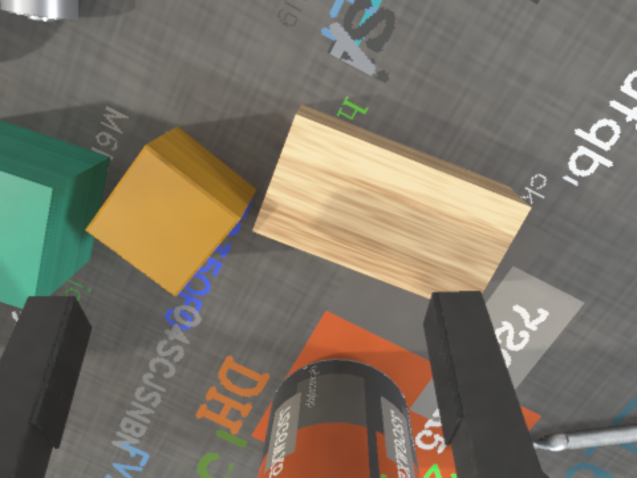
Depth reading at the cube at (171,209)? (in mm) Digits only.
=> 156
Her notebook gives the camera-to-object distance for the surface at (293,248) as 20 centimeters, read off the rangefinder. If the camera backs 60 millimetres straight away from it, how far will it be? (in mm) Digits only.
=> 260
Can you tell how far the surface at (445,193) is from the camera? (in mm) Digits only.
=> 167
